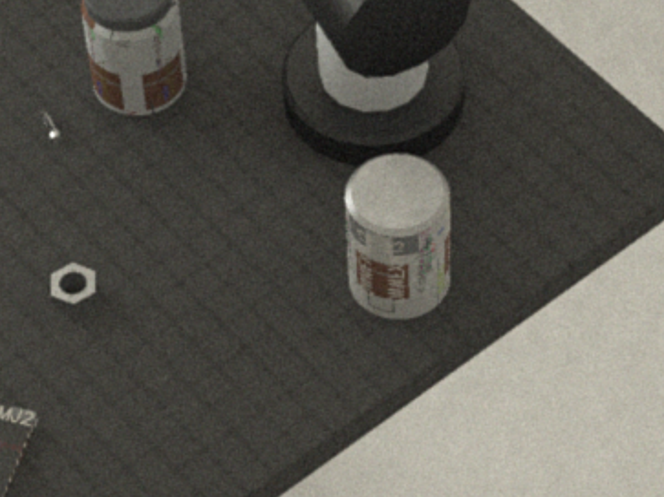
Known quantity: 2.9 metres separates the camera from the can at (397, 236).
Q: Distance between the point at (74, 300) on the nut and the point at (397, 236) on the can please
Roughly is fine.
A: roughly 0.4 metres
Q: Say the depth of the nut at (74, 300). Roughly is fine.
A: roughly 3 metres
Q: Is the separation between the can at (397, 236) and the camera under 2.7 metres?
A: no
